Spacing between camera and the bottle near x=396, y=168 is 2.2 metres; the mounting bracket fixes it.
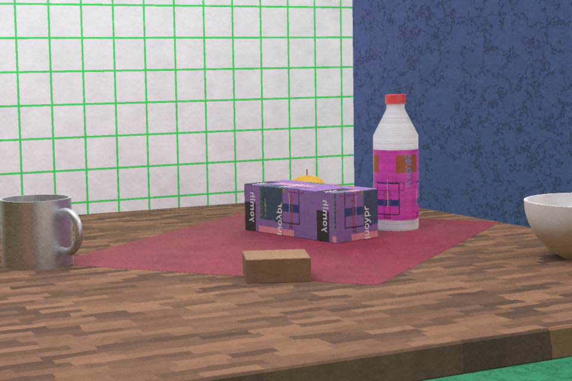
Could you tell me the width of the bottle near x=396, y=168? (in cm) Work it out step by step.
Distance ≈ 220.0 cm, as given
Endpoints: (373, 162), (417, 162)
Span in pixels = 417 - 373 = 44 px
Focal length ≈ 1160 px
Physical span = distance · span in pixels / focal length = 220.0 · 44 / 1160 = 8.3 cm
